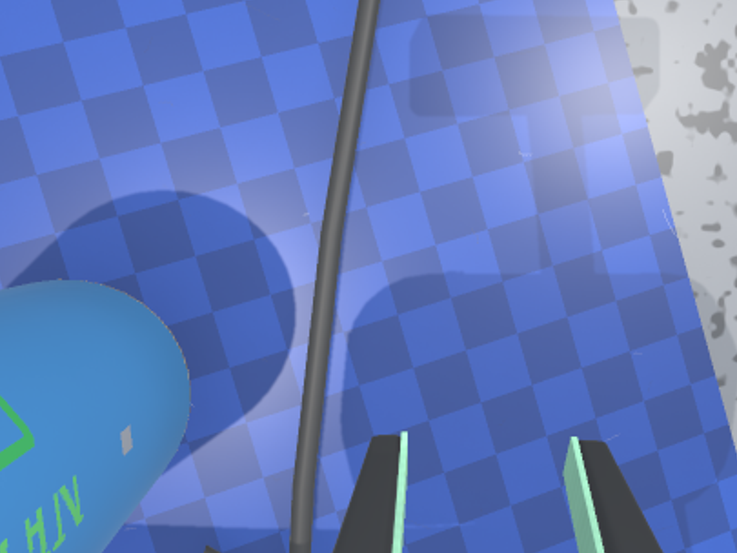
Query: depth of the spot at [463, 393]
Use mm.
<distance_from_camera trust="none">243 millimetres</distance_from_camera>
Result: 182 millimetres
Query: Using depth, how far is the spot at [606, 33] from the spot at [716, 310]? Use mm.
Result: 97 millimetres
